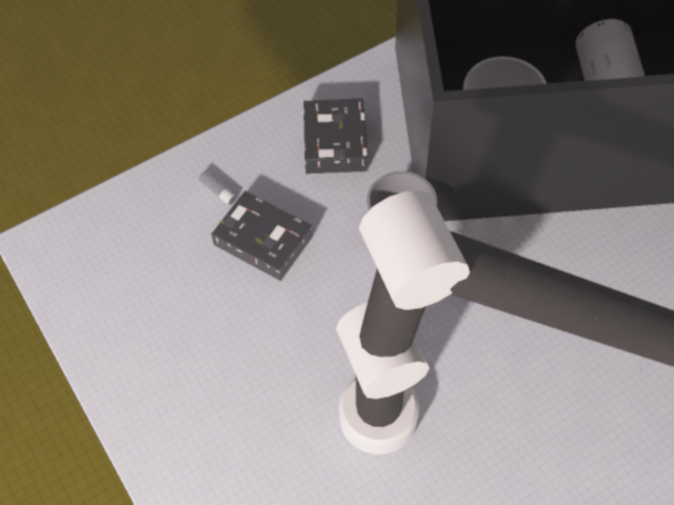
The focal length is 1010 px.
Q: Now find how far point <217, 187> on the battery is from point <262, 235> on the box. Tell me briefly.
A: roughly 9.1 cm
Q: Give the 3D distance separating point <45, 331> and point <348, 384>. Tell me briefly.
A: 33.4 cm or so.
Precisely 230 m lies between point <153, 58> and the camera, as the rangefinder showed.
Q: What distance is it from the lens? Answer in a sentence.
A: Roughly 225.2 cm. The 230 m figure must have the wrong number or unit.
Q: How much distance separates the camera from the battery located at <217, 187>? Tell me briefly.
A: About 115.8 cm.
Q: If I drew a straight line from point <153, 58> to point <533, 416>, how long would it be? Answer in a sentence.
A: I'd say 149 cm.
